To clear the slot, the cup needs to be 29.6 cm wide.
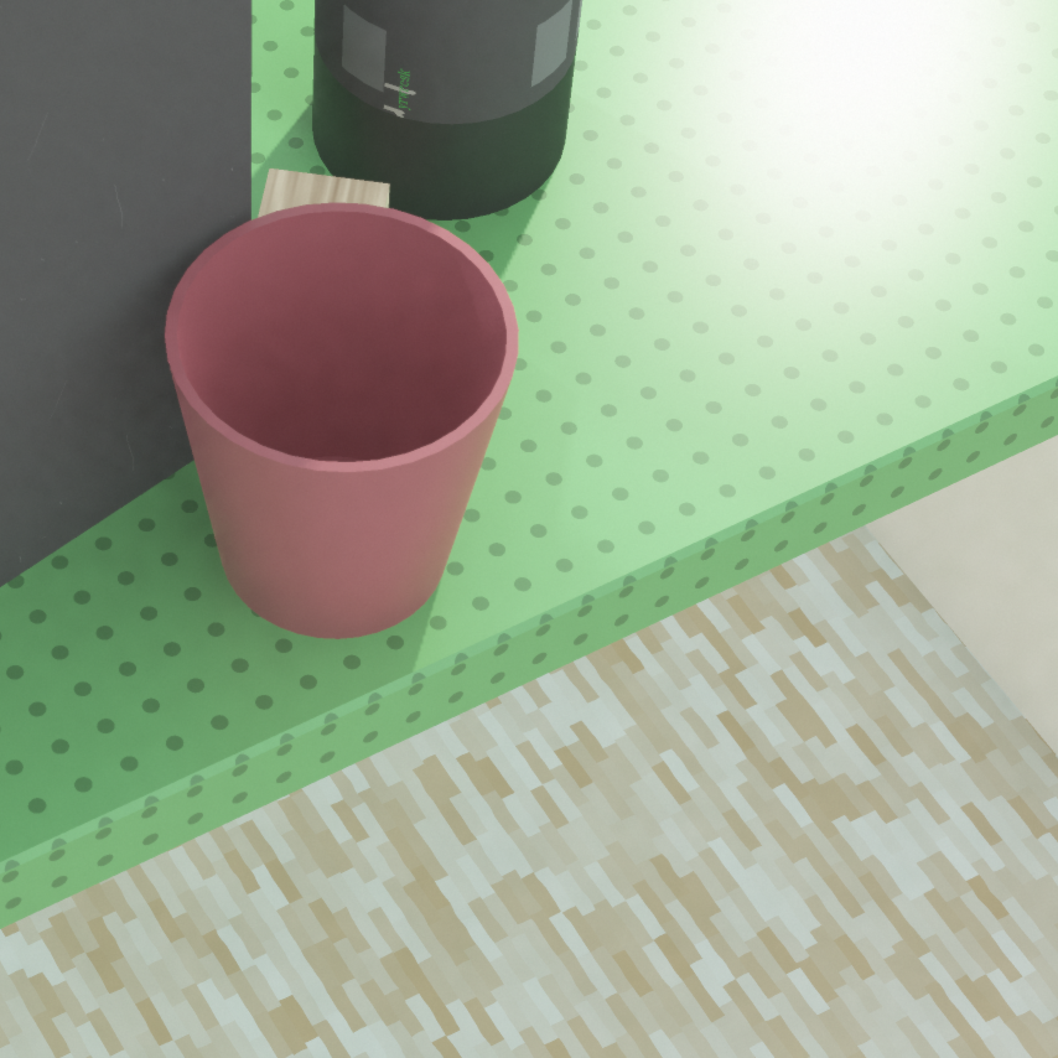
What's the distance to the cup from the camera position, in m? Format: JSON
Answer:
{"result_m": 0.838}
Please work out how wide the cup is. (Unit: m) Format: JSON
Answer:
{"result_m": 0.082}
